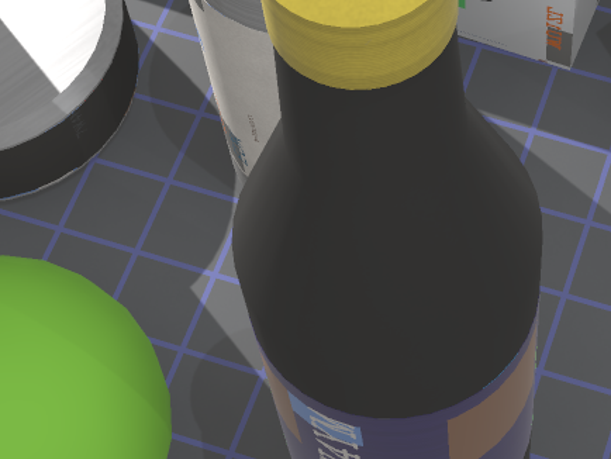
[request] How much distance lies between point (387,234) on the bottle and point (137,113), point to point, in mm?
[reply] 229 millimetres
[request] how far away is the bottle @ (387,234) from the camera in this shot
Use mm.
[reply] 299 millimetres
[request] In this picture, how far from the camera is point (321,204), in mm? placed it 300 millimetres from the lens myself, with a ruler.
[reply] 300 millimetres
